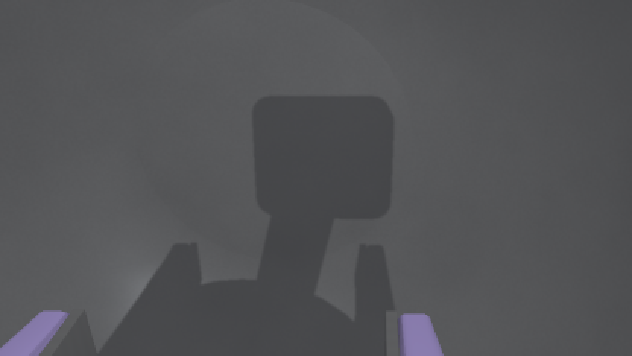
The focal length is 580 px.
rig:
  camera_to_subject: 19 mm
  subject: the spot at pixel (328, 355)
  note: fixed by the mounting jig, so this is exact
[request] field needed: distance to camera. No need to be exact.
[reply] Roughly 19 centimetres. The 19 mm figure must have the wrong number or unit.
